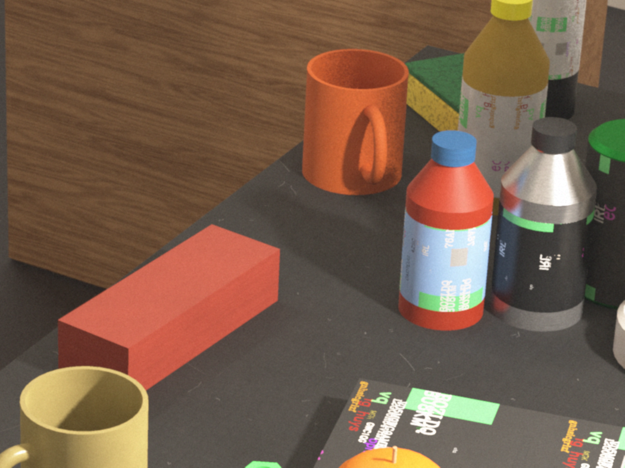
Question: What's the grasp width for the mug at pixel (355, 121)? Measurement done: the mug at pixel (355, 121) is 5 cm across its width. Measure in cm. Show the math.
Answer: True size ≈ 5.0 cm (given)
There's nothing to calculate: the width is 5.0 cm.
